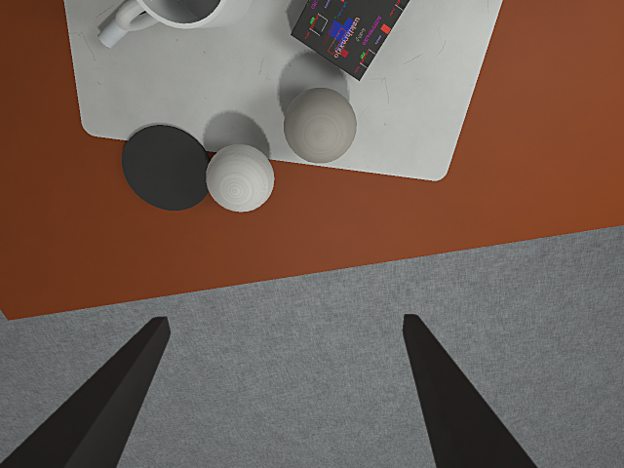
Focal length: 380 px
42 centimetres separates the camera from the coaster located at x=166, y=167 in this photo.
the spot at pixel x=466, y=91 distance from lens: 38.9 centimetres
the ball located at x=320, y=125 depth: 33.6 centimetres
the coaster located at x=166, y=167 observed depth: 42 centimetres
